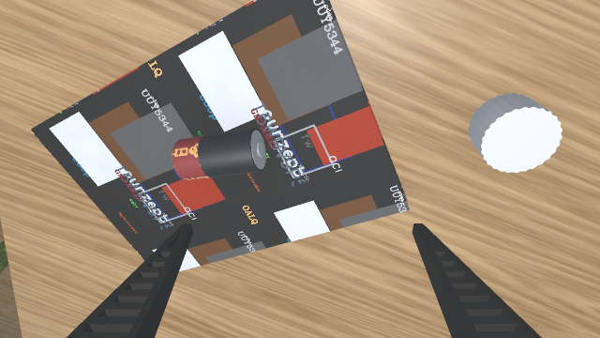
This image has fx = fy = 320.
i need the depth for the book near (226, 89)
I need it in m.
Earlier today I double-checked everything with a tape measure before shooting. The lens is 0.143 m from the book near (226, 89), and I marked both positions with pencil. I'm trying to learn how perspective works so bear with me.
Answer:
0.143 m, as you mentioned.
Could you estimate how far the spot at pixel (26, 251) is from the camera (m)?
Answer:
The depth is 0.236 m.
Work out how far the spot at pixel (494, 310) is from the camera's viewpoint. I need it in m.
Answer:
0.081 m from the camera.
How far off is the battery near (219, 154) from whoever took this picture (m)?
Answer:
The depth is 0.138 m.
